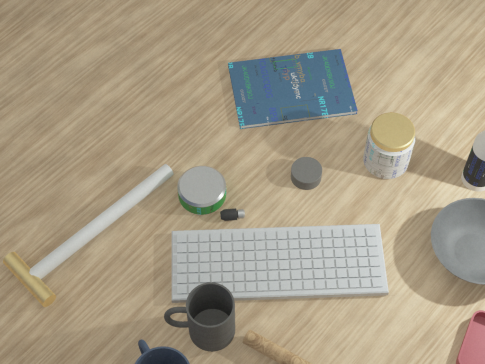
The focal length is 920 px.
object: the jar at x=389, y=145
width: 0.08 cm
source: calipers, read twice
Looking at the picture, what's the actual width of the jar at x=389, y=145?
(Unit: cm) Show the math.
0.08 cm can't be right, so I'll go by the picture.
Depth ≈ 158.4 cm
Edges: (366, 140), (412, 151)
Span in pixels = √((412 − 366)² + (151 − 140)²) = 47 px
Actual span = depth × span in pixels / focal length = 158.4 × 47 / 920 = 8.1 cm
